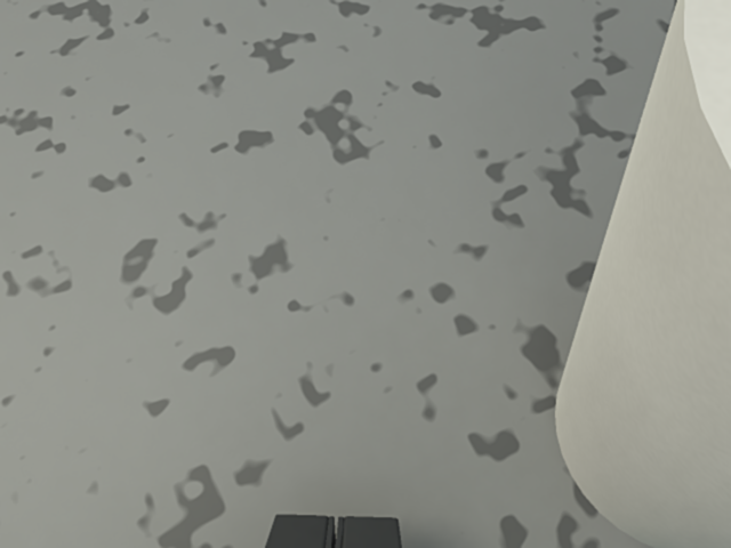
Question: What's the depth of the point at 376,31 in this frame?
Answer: 0.178 meters

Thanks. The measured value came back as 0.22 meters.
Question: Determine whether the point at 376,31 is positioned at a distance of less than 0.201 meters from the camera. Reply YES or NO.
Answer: NO

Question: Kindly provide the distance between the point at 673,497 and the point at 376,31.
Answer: 0.182 meters

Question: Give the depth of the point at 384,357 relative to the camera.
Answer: 0.165 meters

